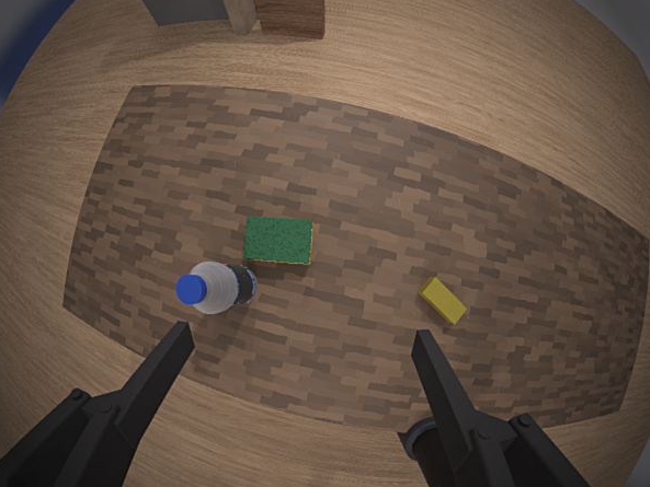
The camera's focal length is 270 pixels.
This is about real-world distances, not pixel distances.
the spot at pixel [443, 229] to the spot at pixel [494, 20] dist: 233 cm
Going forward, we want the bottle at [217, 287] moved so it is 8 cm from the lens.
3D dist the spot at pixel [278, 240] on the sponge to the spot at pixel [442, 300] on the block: 26 cm
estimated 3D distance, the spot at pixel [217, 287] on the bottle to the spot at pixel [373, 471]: 139 cm
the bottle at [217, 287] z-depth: 27 cm
